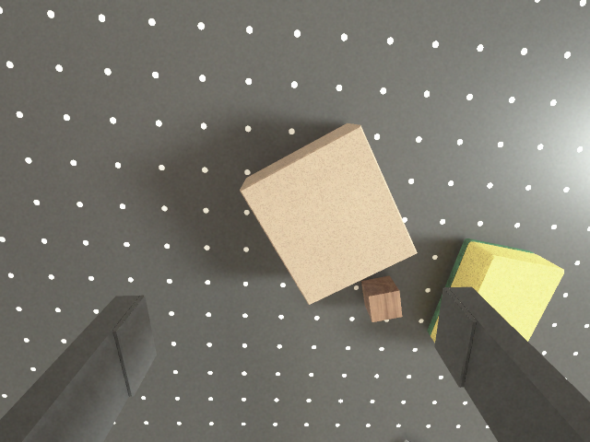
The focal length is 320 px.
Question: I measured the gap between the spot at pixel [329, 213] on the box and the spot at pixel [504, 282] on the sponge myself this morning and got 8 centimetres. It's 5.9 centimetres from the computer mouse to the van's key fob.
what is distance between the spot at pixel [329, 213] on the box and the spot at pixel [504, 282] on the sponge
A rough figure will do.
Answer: You said it's 8 centimetres.

